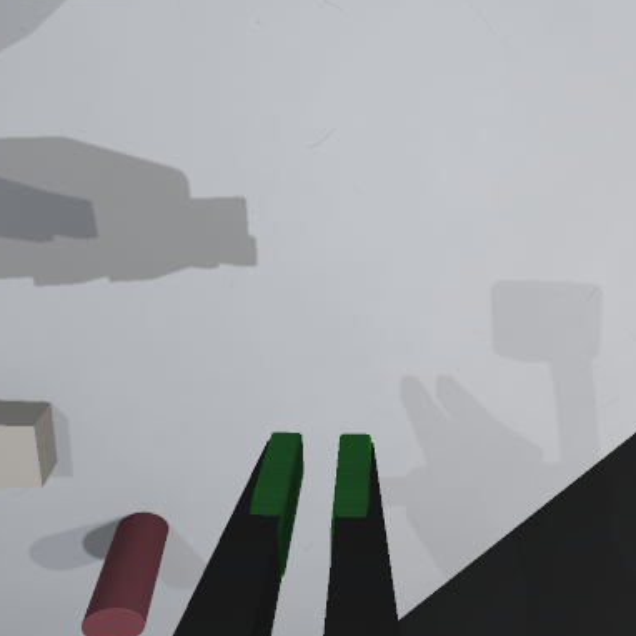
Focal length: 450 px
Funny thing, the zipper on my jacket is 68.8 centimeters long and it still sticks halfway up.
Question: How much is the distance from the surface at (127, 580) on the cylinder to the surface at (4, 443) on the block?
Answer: Just about 8.8 centimeters.

